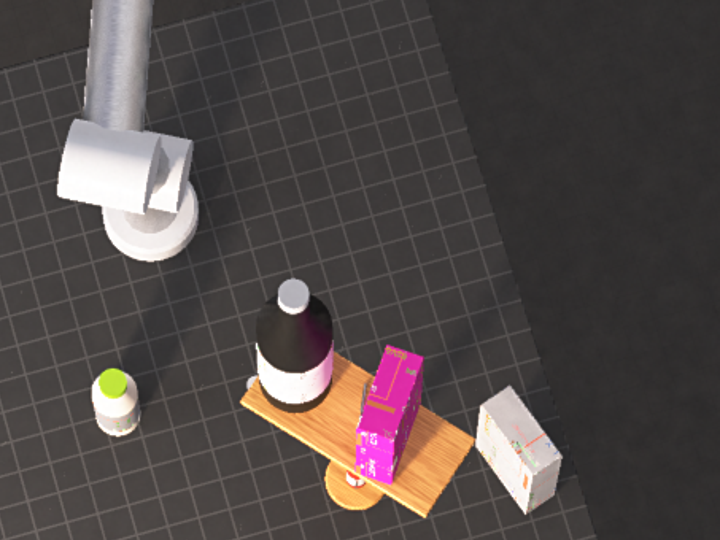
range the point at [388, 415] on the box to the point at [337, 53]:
0.68m.
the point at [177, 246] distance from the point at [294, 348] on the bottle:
0.51m.
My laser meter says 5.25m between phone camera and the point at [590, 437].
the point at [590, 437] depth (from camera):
5.25m.
